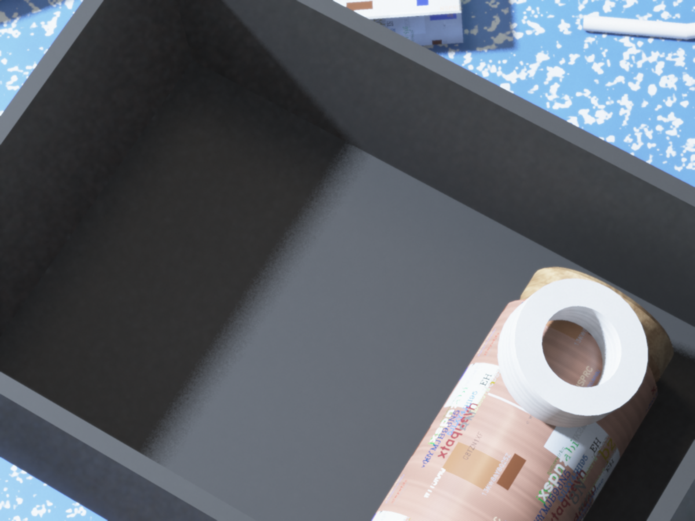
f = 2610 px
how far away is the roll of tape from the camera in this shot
995 mm
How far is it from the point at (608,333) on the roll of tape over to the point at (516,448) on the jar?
56 mm
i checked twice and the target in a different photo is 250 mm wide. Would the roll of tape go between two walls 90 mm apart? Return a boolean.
true
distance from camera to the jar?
992 mm
